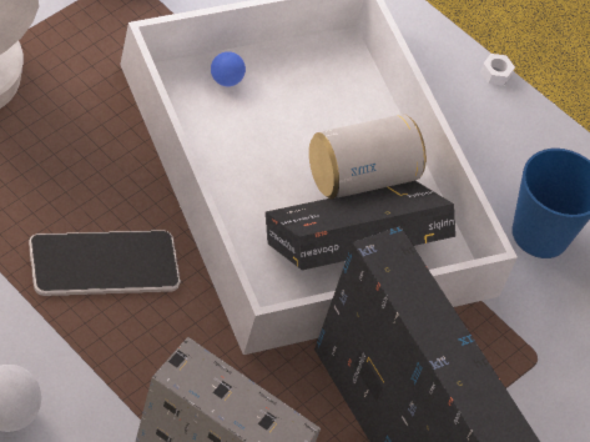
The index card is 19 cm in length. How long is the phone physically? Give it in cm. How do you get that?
Distance from the camera ~ 247.2 cm
Endpoints: (32, 265), (176, 260)
Size in the image = sqrt((176 - 32)**2 + (265 - 260)**2) = 144 px
Focal length ~ 2330 px
Real size = distance from the camera * size in the image / focal length = 247.2 * 144 / 2330 = 15.3 cm
